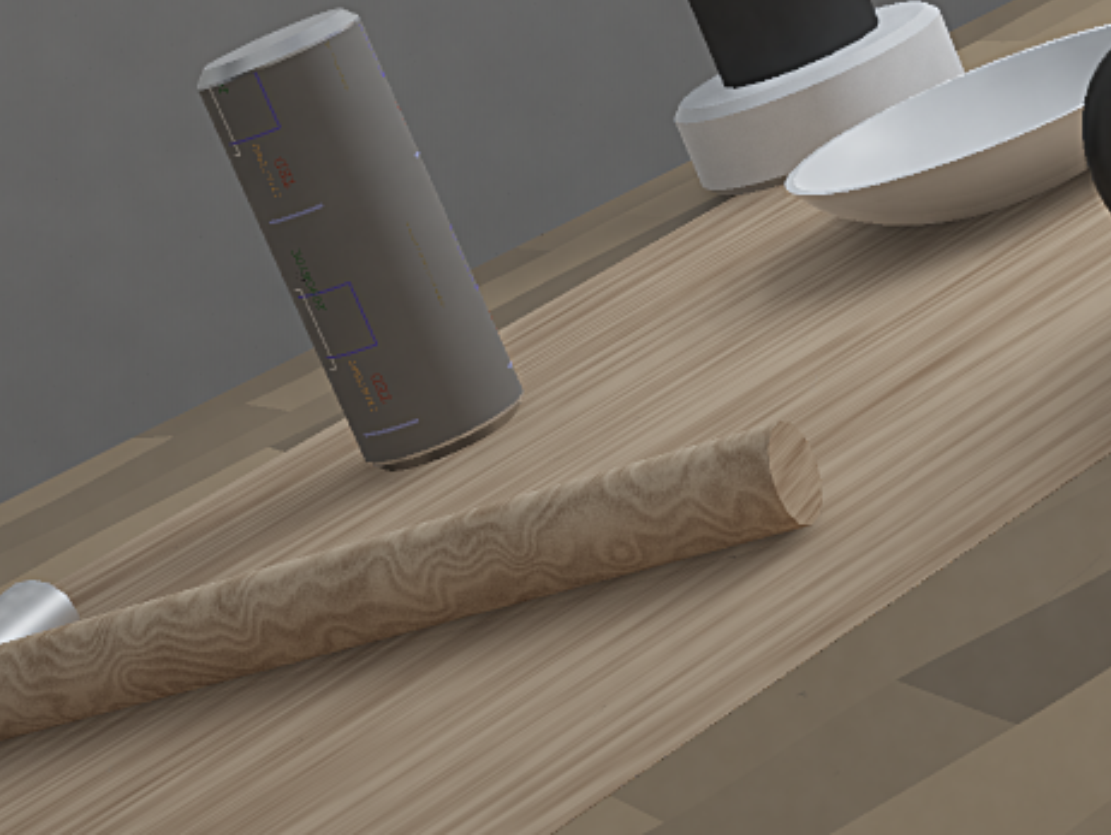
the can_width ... 5 centimetres
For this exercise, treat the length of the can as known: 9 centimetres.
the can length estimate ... 9 centimetres
